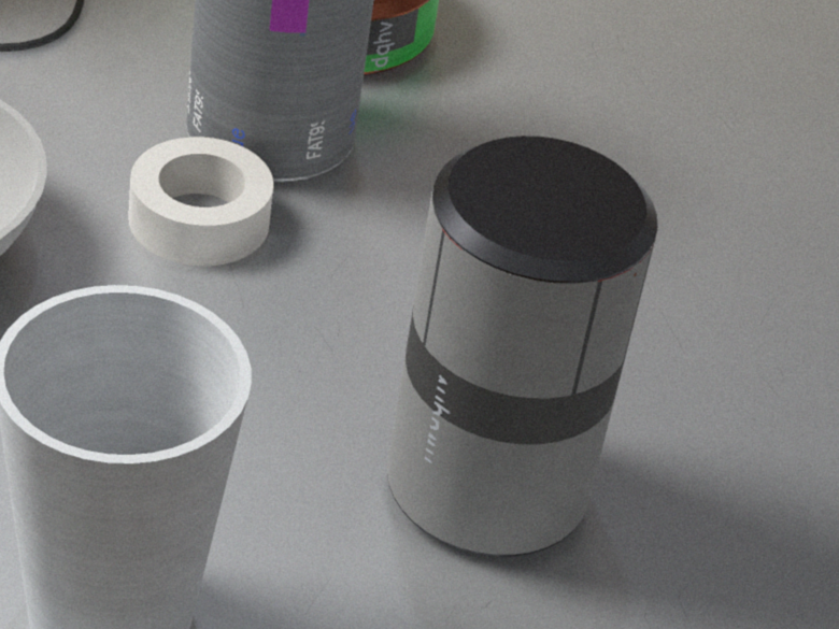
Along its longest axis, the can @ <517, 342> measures 5.2 inches.
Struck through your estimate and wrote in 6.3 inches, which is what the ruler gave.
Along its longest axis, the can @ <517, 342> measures 6.3 inches.
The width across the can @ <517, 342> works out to 3 inches.
